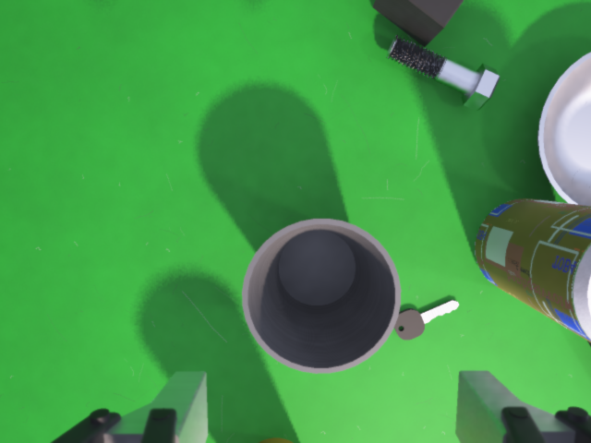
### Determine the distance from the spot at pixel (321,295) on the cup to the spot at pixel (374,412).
approx. 0.096 m

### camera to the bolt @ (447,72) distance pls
approx. 0.28 m

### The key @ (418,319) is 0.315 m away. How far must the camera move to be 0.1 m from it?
0.215 m

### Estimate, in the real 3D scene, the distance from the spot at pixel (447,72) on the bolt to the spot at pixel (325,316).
approx. 0.175 m

